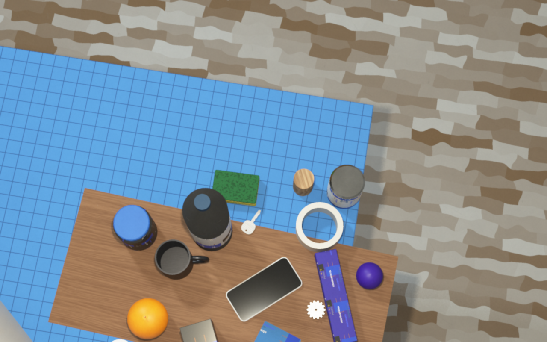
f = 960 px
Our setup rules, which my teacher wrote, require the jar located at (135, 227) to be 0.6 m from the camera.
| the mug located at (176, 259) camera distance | 2.1 m. |
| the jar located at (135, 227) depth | 2 m. |
